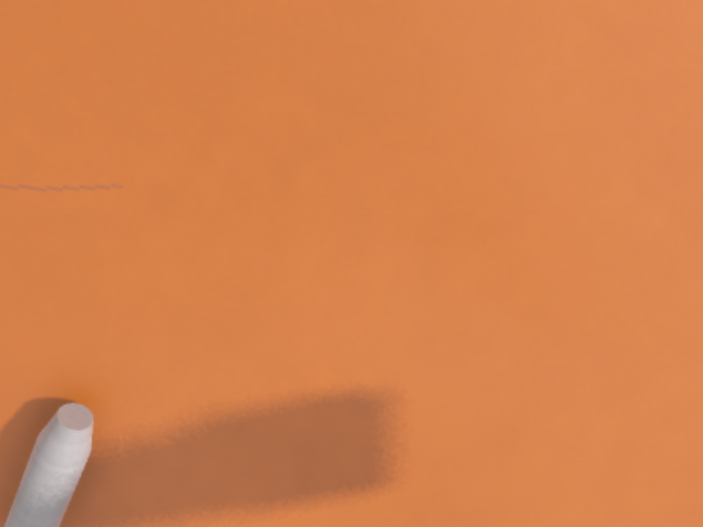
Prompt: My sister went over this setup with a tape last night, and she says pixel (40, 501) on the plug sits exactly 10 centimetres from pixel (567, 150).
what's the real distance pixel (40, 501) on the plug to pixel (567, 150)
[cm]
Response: 10 centimetres

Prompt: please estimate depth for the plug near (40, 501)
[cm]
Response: 14.9 centimetres

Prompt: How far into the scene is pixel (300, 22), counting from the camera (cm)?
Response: 11.2 centimetres

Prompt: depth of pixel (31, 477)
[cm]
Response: 14.8 centimetres

